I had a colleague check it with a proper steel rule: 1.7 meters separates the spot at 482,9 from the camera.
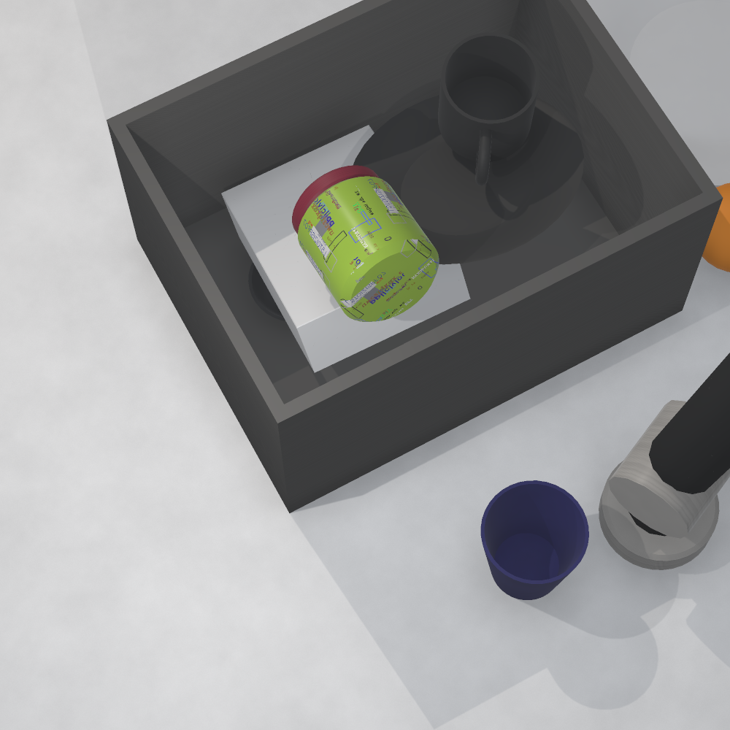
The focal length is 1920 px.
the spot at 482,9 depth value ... 1.7 meters
